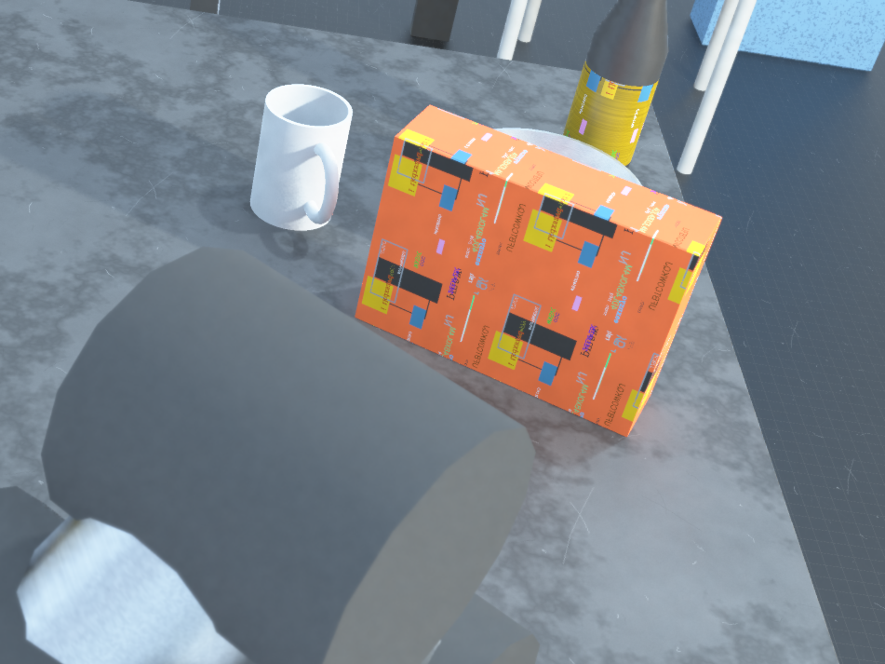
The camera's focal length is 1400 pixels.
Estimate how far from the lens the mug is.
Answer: 1039 mm.
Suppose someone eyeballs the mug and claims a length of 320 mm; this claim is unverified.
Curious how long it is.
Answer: About 111 mm.
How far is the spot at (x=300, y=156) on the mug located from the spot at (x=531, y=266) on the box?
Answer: That's roughly 217 mm.
